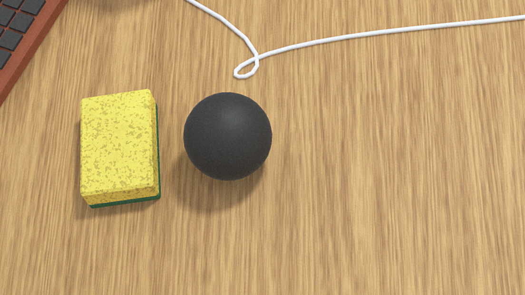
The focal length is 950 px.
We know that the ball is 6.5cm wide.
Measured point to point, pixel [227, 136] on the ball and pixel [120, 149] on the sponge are 9.8cm apart.
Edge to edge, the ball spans 6.5cm.
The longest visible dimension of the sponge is 8.8cm.
